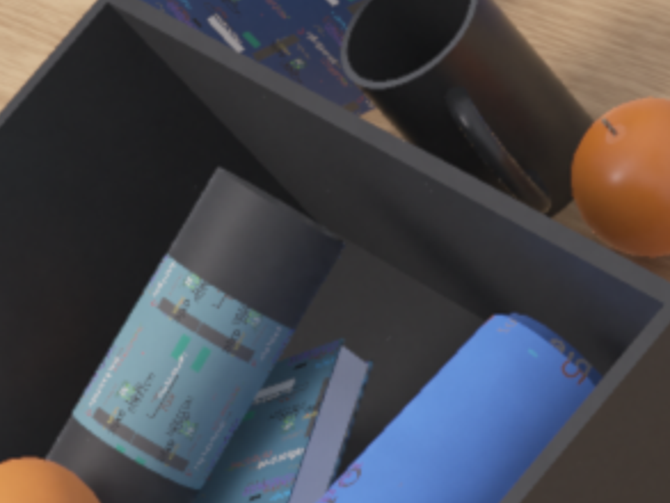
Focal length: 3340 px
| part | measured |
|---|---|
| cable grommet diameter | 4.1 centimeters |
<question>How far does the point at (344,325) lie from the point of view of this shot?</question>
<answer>~149.4 centimeters</answer>
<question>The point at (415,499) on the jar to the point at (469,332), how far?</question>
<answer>~23.4 centimeters</answer>
